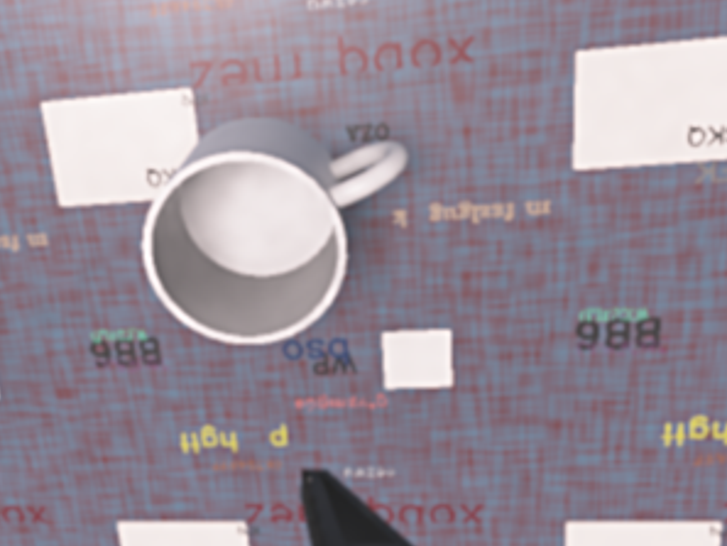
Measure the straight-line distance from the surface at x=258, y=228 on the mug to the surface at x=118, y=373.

about 127 mm

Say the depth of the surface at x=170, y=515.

about 494 mm

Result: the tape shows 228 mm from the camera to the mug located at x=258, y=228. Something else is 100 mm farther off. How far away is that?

328 mm

